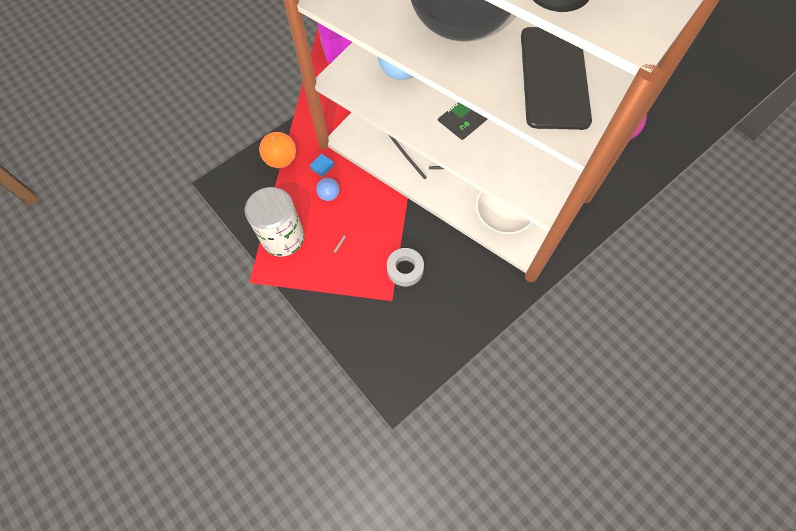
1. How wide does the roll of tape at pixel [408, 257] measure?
60 millimetres
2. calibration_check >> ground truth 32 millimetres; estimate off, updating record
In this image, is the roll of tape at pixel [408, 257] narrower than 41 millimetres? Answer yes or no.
yes
